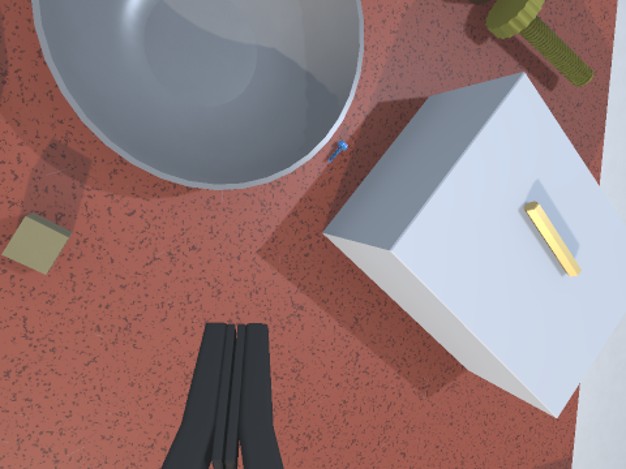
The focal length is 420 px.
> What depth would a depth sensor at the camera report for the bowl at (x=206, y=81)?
About 25.5cm.
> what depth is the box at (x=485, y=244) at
About 26.3cm.
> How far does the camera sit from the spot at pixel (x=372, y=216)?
About 27.2cm.
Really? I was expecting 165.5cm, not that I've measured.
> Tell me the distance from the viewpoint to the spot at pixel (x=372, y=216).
About 27.2cm.
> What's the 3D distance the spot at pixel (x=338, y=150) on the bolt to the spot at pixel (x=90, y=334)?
About 20.1cm.
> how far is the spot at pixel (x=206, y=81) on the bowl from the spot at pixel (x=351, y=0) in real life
About 9.6cm.
